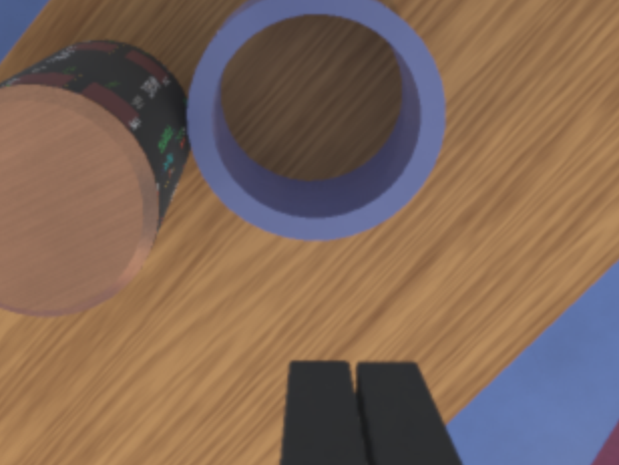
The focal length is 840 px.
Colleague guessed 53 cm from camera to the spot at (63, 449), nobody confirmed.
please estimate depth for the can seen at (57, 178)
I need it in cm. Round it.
Roughly 24 cm
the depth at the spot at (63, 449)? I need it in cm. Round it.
Roughly 40 cm
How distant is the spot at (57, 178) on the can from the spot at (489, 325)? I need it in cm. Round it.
Roughly 22 cm
